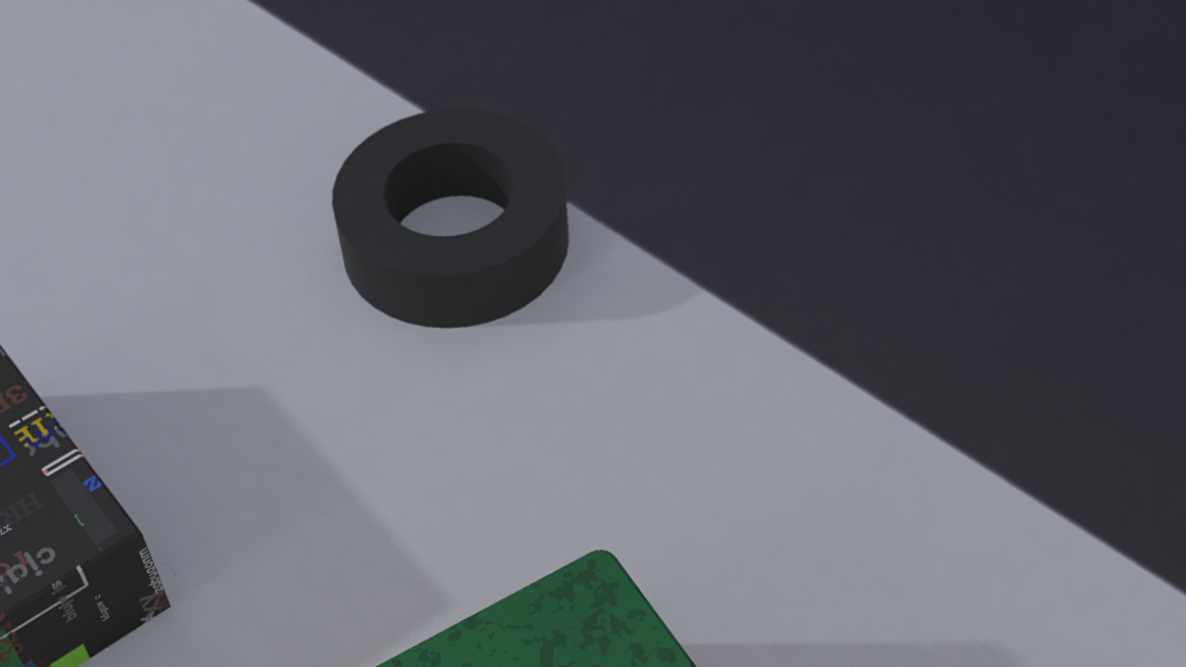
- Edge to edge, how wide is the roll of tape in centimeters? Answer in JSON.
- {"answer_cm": 5.5}
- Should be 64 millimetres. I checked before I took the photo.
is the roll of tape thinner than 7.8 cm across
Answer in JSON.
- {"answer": true}
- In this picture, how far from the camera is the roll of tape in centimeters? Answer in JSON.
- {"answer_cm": 47.8}
